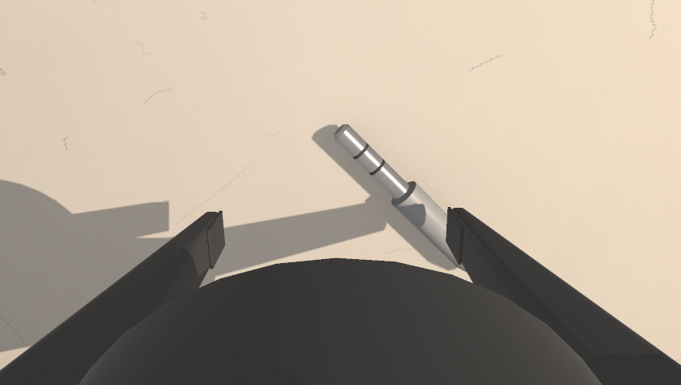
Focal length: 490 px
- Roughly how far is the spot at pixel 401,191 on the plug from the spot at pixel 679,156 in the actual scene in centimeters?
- About 8.8 cm, straight-line.
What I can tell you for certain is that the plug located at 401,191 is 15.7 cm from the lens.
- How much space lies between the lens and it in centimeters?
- 15.7 cm from the camera.
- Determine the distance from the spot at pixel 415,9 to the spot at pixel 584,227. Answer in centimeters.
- 9.4 cm
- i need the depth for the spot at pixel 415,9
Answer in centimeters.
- 14 cm.
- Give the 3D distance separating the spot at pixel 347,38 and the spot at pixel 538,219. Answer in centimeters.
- 8.8 cm
